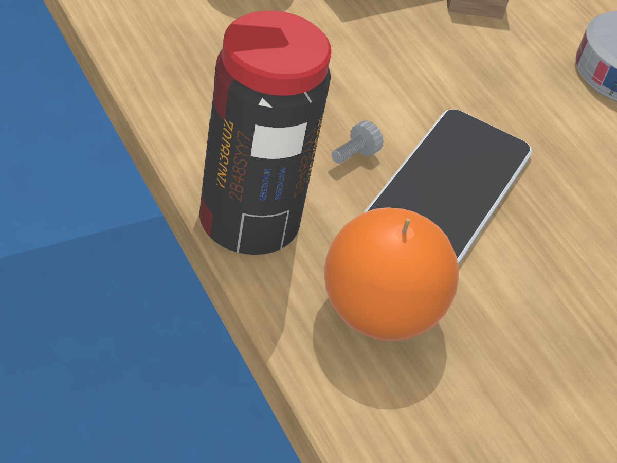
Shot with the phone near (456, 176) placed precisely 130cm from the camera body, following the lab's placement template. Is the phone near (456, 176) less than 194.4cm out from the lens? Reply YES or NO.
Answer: YES.
